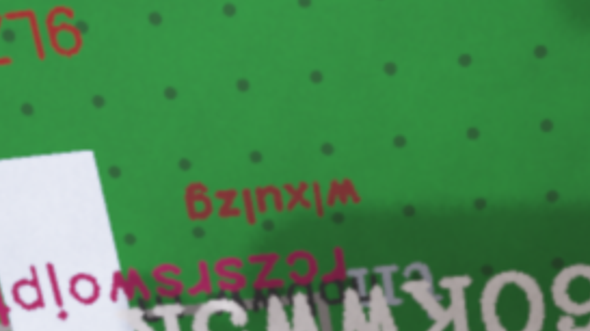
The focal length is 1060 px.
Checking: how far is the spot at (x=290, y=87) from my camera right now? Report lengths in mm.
152
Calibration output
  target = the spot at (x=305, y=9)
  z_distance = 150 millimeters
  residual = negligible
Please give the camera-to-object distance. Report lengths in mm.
150
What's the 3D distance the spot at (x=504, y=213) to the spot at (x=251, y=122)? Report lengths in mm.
39
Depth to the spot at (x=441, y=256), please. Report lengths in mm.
157
